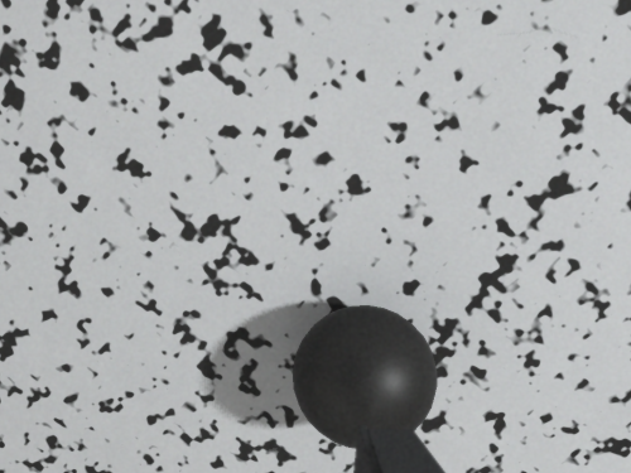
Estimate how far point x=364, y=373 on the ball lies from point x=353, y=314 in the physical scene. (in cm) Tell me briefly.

1.8 centimetres

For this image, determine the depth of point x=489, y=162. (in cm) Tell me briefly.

Depth: 22.3 centimetres.

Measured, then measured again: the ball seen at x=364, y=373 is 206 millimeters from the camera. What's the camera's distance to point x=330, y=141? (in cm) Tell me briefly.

That's 22.5 centimetres.

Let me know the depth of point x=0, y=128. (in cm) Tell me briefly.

The camera is 22.4 centimetres from point x=0, y=128.

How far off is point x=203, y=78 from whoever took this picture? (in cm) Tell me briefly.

That's 22 centimetres.

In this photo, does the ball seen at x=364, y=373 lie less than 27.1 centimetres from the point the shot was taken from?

yes

